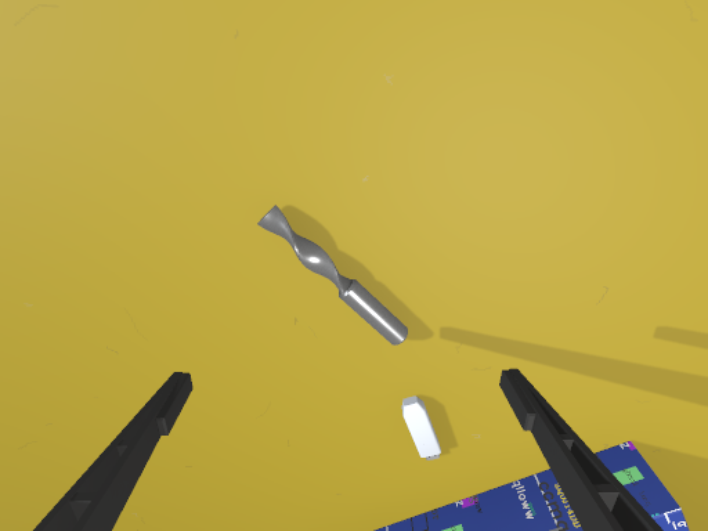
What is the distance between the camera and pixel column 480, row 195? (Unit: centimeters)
15.8 cm
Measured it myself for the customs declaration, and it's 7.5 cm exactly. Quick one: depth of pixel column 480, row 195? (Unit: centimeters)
7.5 cm
